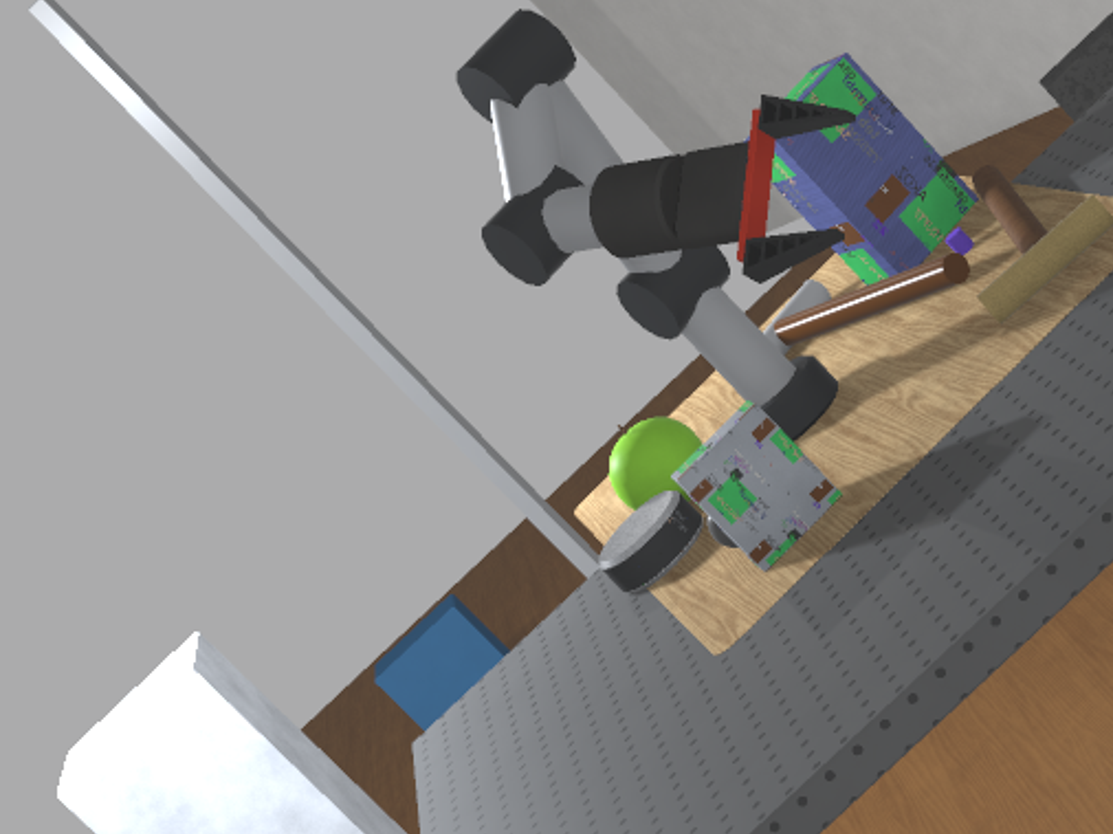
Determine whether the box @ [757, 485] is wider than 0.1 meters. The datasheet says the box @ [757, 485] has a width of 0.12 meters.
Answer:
yes
